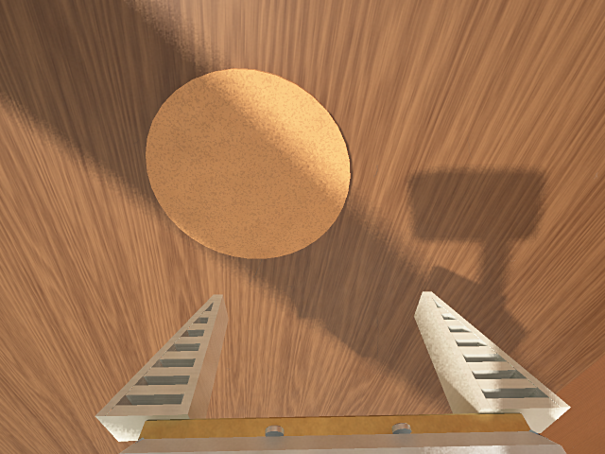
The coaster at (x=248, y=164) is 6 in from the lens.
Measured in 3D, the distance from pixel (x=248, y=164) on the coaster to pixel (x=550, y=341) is 12 in.
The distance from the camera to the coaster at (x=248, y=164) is 6 in.
